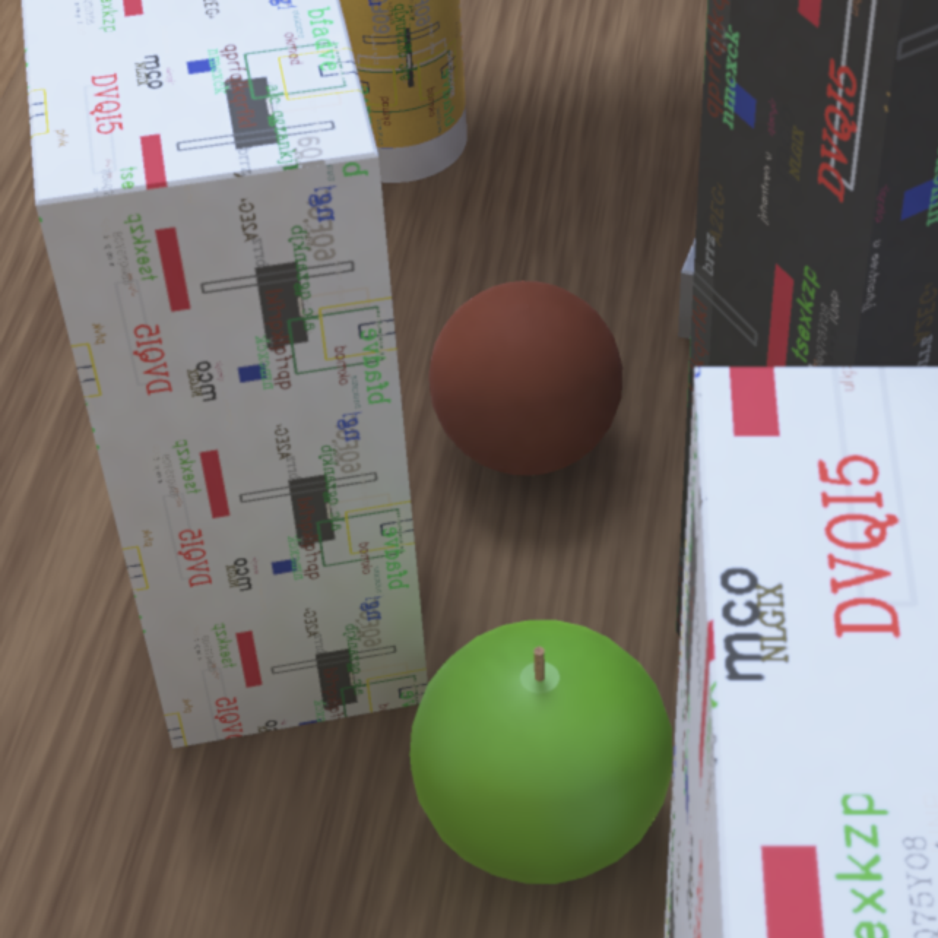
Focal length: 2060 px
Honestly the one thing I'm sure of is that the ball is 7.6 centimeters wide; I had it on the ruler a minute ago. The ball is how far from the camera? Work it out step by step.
Physical size: about 7.6 cm, as given
Edge pixels: (435, 342), (615, 413)
Size in pixels = sqrt((615 - 435)^2 + (413 - 342)^2) = 193 px
Distance from the camera = focal length * physical size / size in pixels = 2060 * 7.6 / 193 = 81.1 cm
